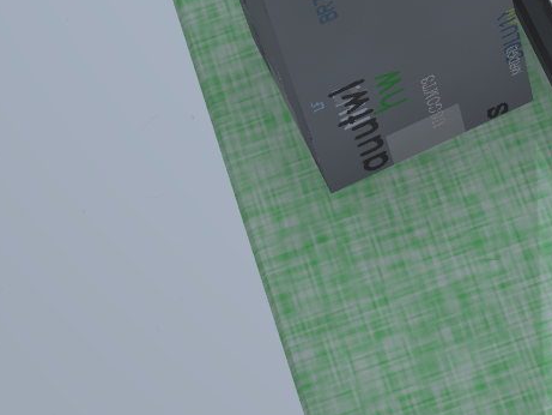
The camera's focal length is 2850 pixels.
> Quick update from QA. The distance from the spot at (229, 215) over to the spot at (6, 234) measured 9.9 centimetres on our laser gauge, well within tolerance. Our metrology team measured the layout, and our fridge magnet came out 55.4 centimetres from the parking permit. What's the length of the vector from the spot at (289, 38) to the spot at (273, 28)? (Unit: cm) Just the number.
0.7
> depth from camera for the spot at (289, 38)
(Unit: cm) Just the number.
62.2
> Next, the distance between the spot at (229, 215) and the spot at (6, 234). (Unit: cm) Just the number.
9.9
